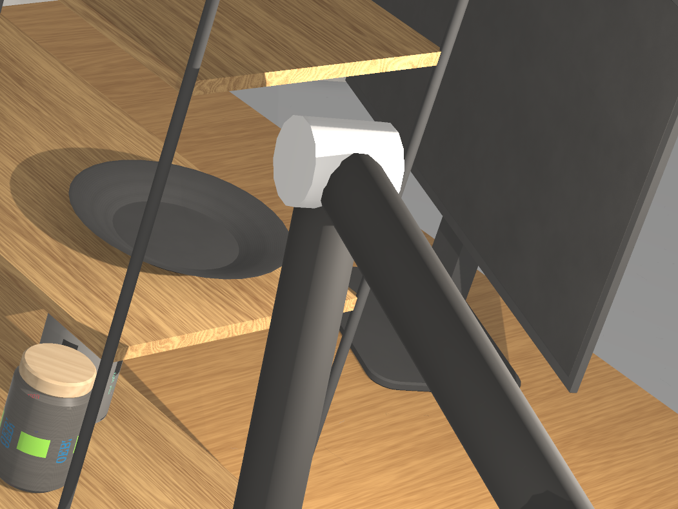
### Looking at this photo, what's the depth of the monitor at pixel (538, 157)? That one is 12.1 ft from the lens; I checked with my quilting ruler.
12.1 ft

